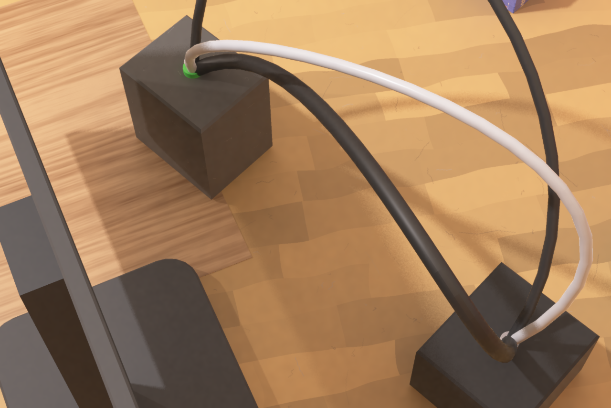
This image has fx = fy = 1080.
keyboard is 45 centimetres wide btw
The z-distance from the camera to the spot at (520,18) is 100.5 centimetres.
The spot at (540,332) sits 77.2 centimetres from the camera.
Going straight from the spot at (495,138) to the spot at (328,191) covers 29.6 centimetres.
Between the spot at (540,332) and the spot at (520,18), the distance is 35.3 centimetres.
